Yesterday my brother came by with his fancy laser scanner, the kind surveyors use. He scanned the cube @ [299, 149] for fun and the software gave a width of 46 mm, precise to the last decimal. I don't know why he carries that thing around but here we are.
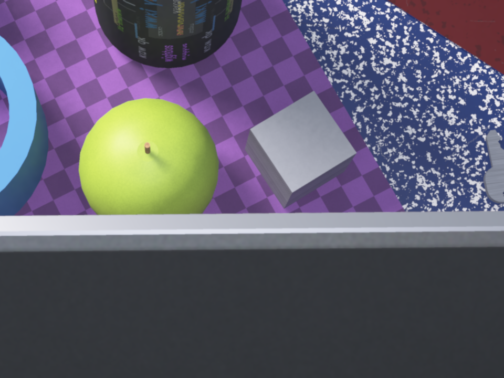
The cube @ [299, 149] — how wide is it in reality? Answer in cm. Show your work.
Actual size: about 4.6 cm (from the question)
So the width is 4.6 cm.
